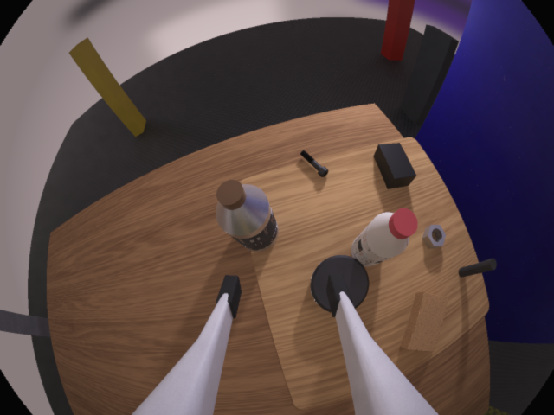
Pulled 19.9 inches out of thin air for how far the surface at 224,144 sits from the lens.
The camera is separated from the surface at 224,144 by 16.8 inches.
